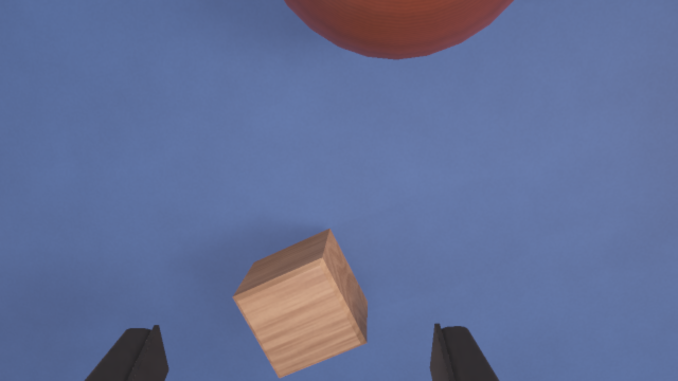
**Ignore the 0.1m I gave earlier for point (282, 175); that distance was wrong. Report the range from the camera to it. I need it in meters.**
0.136m

